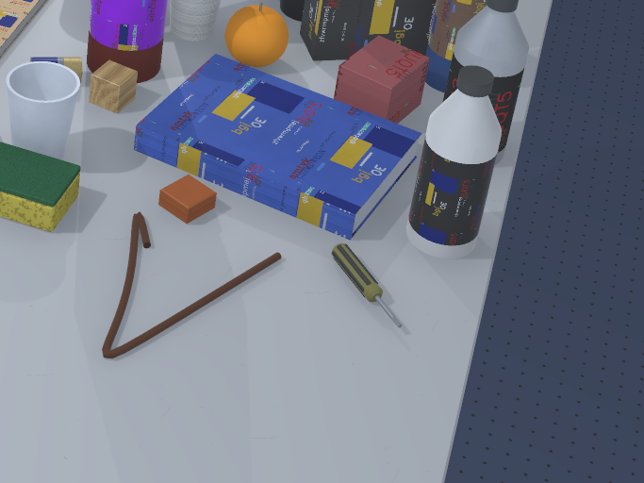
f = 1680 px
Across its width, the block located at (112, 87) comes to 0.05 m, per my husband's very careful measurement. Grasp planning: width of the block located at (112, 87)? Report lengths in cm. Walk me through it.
Physical size ≈ 5.0 cm (given)
So the width is 5.0 cm.
